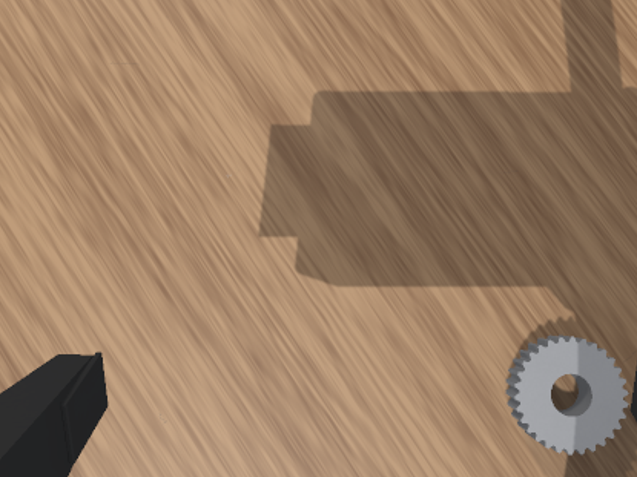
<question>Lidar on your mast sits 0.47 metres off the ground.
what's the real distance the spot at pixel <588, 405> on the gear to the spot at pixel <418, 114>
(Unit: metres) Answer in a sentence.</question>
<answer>The spot at pixel <588, 405> on the gear and the spot at pixel <418, 114> are 0.109 metres apart.</answer>
